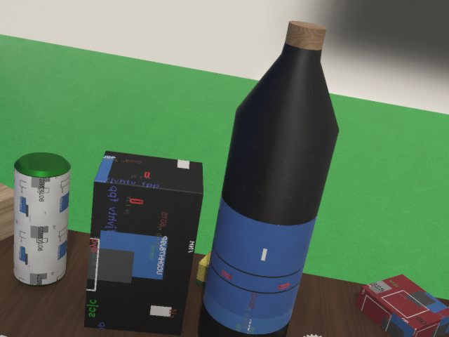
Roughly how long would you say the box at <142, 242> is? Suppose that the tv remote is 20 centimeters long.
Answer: 17 centimeters
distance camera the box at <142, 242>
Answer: 48.6 centimeters
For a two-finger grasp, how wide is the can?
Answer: 5.1 centimeters
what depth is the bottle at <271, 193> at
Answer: 43.5 centimeters
